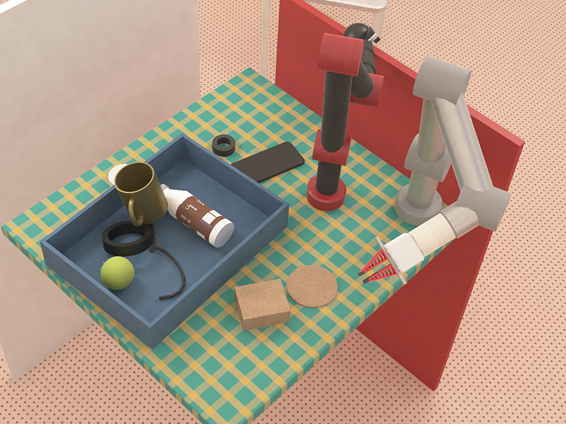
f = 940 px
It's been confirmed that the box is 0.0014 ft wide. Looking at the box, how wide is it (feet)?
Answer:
0.0014 ft can't be right. It looks like about 0.3 ft.
